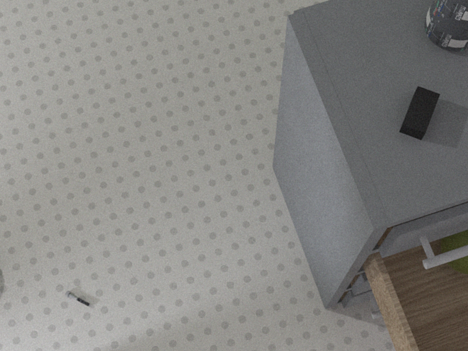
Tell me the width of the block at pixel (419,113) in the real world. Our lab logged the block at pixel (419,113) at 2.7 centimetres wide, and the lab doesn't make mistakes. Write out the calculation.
True size: about 2.7 cm (given)
So the width is 2.7 cm.
